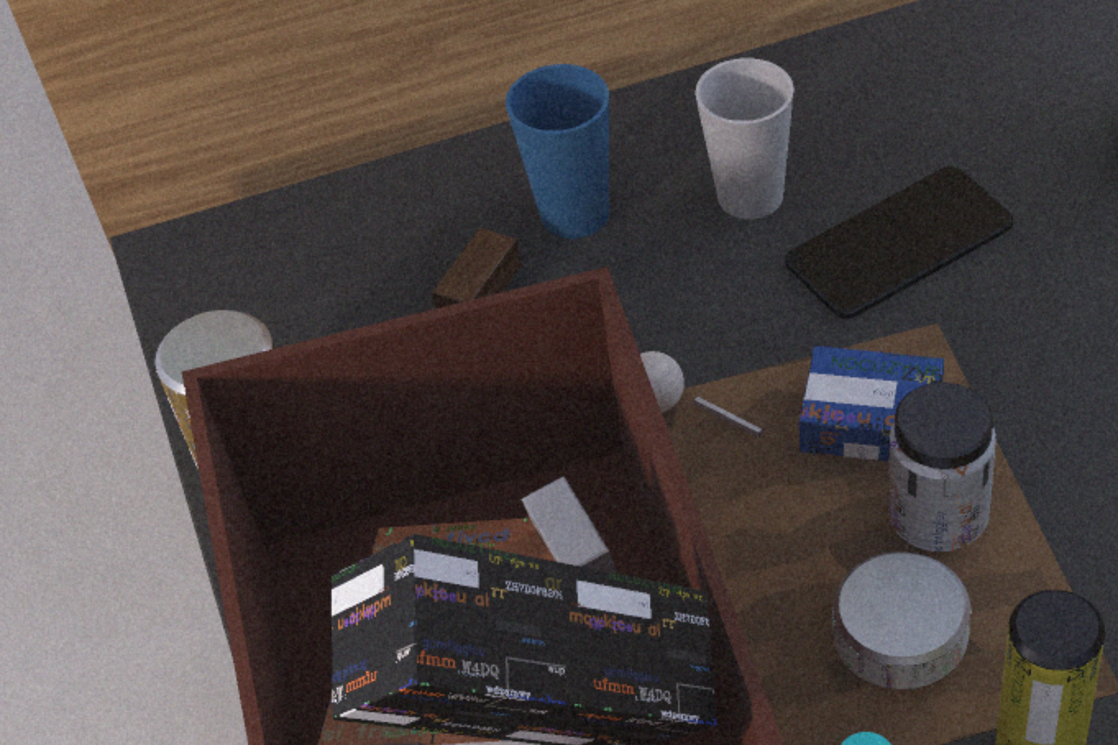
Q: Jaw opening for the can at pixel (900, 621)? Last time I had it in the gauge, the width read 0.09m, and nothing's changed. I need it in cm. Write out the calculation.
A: Real size ≈ 9.0 cm (given)
There's nothing to calculate: the width is 9.0 cm.
